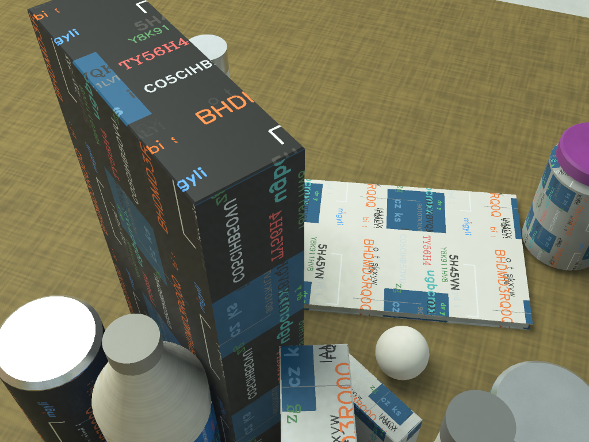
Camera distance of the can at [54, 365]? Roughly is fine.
Roughly 45 centimeters
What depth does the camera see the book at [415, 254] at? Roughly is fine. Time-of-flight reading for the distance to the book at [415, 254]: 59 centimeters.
59 centimeters
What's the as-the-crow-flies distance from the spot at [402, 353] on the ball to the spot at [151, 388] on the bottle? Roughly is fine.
Roughly 21 centimeters
